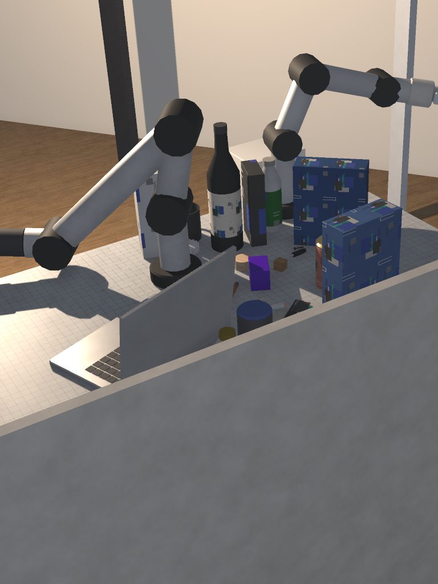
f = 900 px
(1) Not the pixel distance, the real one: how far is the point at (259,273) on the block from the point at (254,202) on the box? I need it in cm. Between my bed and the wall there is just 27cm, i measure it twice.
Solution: Roughly 21 centimeters.
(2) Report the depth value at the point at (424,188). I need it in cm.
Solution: Roughly 435 centimeters.
